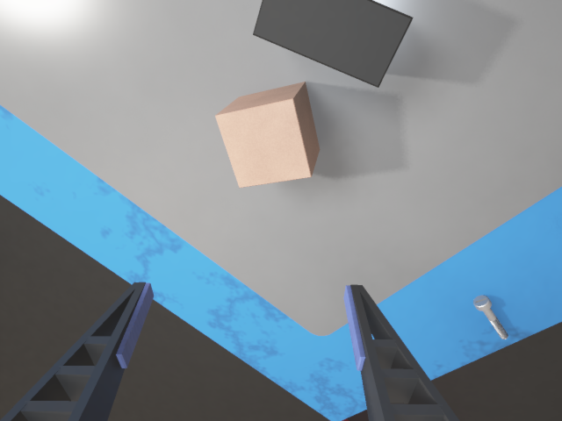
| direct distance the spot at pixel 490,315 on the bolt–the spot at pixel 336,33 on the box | 0.232 meters. |
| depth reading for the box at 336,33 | 0.165 meters. |
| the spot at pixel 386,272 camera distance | 0.278 meters. |
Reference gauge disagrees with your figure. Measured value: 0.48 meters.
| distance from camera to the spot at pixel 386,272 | 0.48 meters. |
